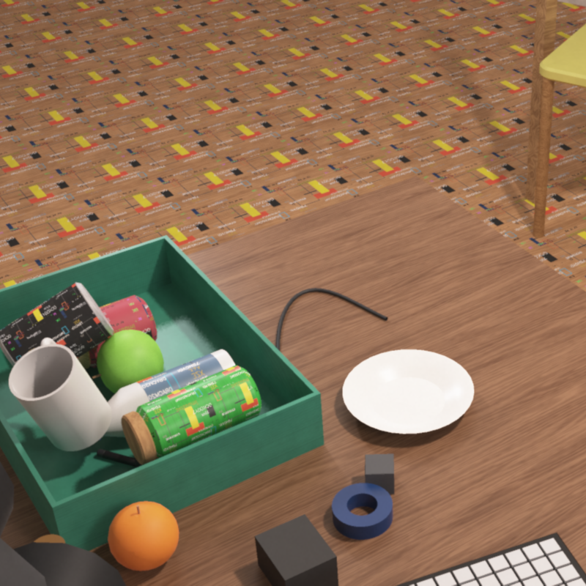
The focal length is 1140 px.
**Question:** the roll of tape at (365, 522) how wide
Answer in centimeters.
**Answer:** About 6.2 centimeters

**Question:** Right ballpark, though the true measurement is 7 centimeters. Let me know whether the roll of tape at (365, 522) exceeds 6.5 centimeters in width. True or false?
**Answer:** True

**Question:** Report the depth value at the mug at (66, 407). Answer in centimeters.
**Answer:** About 132.1 centimeters

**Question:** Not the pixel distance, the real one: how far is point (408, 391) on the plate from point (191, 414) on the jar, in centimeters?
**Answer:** About 31.8 centimeters

